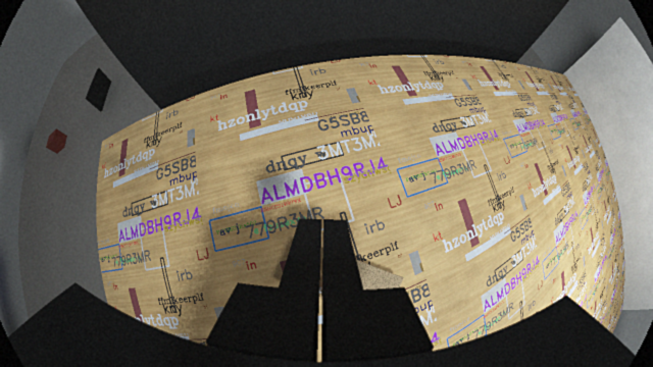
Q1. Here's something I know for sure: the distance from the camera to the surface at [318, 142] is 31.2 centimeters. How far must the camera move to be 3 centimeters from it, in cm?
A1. It works out to 28.2 centimeters.

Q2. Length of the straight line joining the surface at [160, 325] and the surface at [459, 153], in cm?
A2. The direct distance between the surface at [160, 325] and the surface at [459, 153] works out to 55.7 centimeters.

